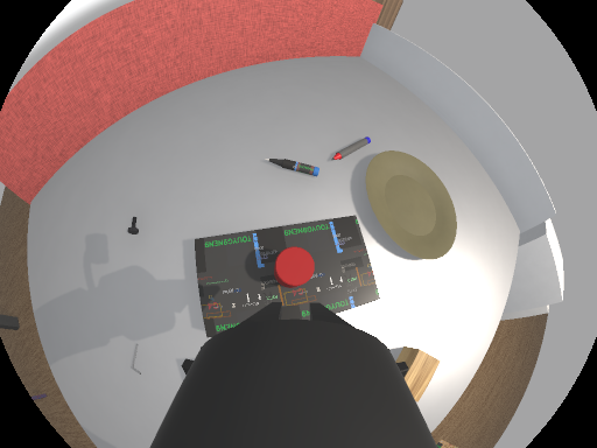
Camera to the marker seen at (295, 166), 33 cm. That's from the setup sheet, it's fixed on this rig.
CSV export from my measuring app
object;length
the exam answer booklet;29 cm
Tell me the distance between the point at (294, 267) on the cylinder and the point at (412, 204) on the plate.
In the real scene, the point at (294, 267) on the cylinder and the point at (412, 204) on the plate are separated by 29 cm, point to point.
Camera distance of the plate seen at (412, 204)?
Seen from the camera, the plate seen at (412, 204) lies at a depth of 36 cm.
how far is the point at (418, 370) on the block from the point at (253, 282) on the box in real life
The point at (253, 282) on the box and the point at (418, 370) on the block are 28 cm apart.
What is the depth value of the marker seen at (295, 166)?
The distance from the camera to the marker seen at (295, 166) is 33 cm.
